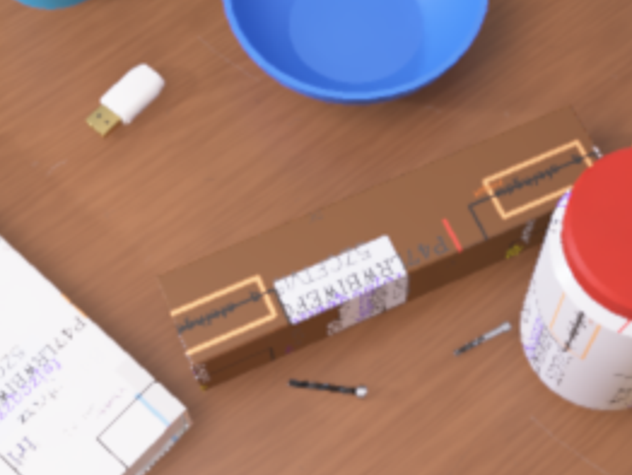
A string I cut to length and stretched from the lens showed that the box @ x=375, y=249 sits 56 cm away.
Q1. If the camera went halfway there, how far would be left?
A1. 28 cm

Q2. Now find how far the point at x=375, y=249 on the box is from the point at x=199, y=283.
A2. 8 cm

